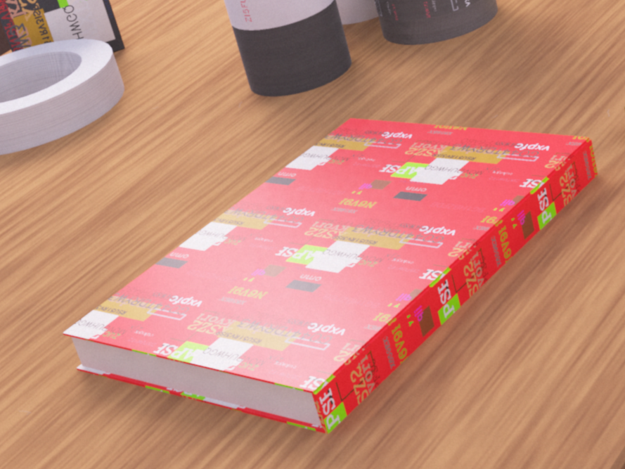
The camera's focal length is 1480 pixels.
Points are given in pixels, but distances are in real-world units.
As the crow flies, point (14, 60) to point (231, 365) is 17.4 inches.
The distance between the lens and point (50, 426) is 22.5 inches.
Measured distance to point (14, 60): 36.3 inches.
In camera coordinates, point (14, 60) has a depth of 36.3 inches.
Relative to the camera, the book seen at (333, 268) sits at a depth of 23.1 inches.
